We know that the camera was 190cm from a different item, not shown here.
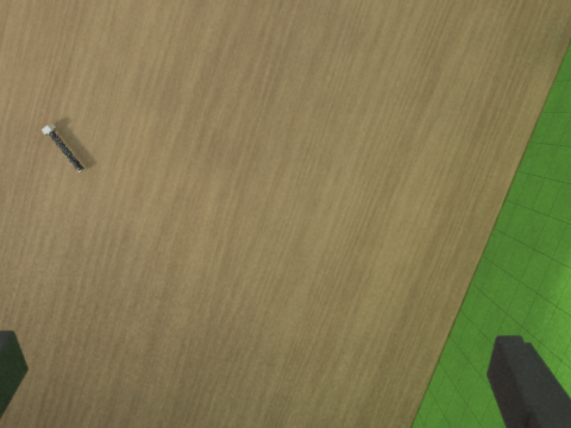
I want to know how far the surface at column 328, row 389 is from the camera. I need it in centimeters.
23.1 cm.

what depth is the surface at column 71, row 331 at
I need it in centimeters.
22.3 cm.

